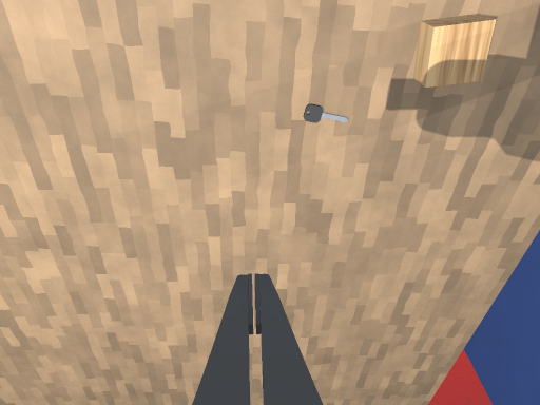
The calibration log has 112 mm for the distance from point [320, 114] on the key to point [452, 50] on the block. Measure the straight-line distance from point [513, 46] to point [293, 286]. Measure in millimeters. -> 334 mm.
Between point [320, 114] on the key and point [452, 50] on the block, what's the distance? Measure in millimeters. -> 112 mm.
